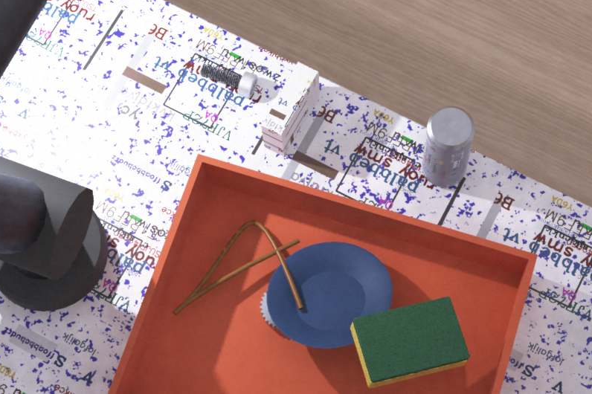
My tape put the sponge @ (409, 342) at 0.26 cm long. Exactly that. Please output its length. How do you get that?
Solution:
0.26 cm can't be right, so I'll go by the picture.
Distance ≈ 156.9 cm
Edge pixels: (359, 354), (460, 329)
Size in pixels = √((460 − 359)² + (354 − 329)²) = 104 px
Focal length ≈ 1460 px
True size = distance × size in pixels / focal length = 156.9 × 104 / 1460 = 11.2 cm
